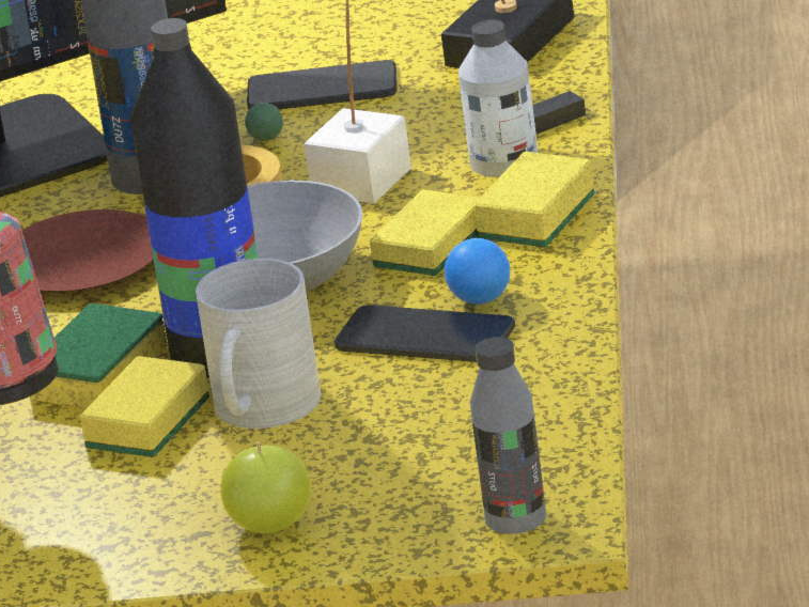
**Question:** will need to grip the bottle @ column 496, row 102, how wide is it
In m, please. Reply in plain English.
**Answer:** Probably around 0.06 meters.

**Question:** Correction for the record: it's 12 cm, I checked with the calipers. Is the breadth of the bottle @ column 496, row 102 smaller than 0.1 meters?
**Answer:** no

